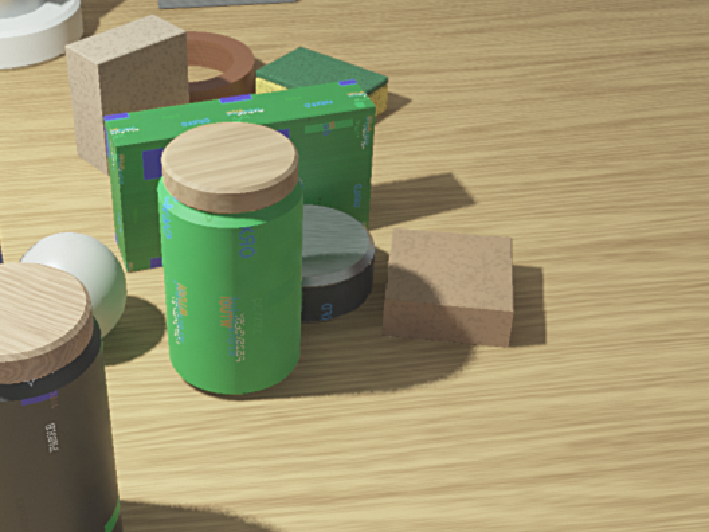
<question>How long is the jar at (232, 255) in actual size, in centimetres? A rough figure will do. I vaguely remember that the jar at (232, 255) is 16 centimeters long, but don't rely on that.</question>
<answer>15 centimeters</answer>
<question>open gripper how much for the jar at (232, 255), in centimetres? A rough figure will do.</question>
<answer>7 centimeters</answer>
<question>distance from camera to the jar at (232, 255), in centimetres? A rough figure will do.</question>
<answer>59 centimeters</answer>
